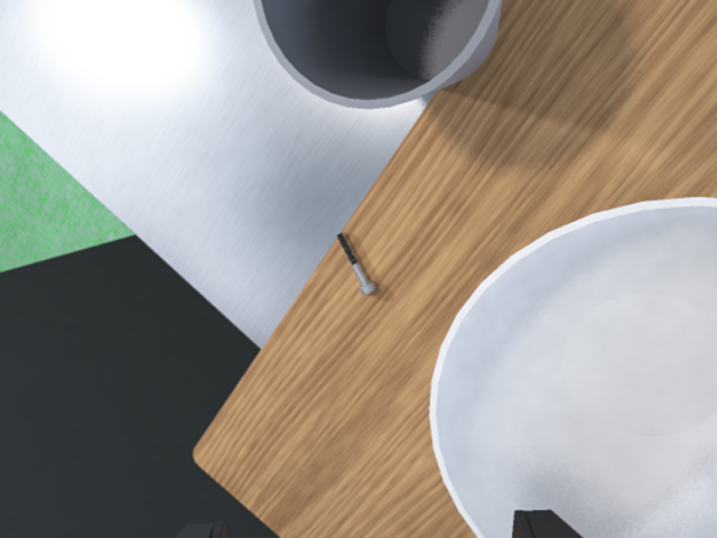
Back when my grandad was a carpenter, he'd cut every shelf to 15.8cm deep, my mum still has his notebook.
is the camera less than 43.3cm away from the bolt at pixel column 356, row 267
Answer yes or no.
Yes.

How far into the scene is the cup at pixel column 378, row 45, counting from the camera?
Approximately 27.4cm.

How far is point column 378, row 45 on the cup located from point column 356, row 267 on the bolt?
Approximately 12.1cm.

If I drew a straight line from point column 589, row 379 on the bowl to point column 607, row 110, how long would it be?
Approximately 14cm.

